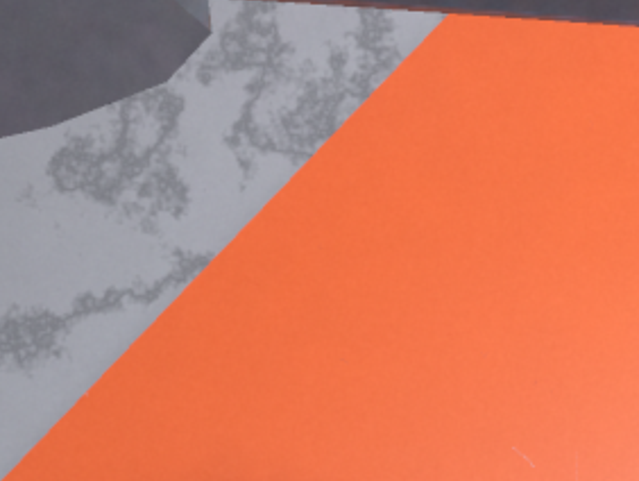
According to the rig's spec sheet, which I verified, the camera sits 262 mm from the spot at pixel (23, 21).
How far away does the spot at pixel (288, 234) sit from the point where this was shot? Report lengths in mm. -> 897
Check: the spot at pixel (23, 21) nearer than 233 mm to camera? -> no
